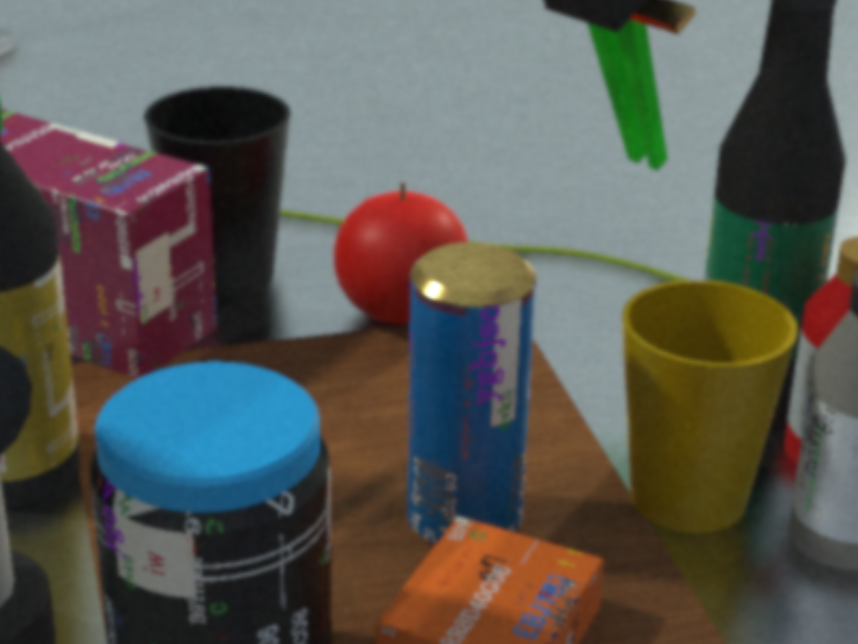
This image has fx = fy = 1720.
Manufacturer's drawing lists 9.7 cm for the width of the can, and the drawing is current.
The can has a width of 9.7 cm.
